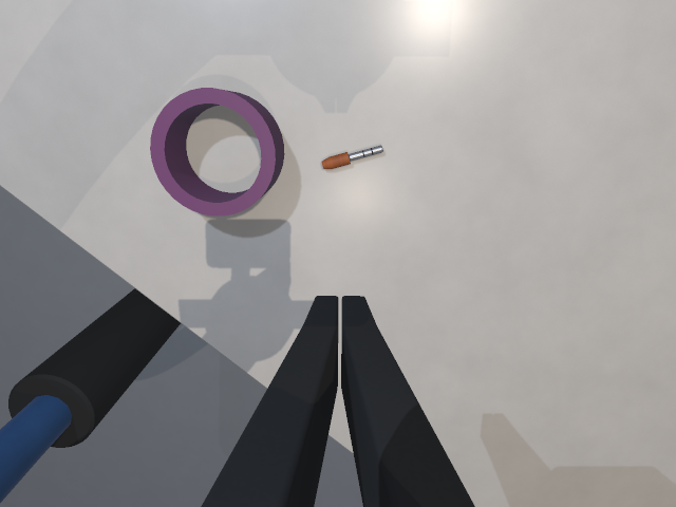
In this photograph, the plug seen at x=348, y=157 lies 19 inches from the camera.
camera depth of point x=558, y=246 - 20 inches
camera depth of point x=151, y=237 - 21 inches
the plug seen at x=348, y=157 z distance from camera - 19 inches
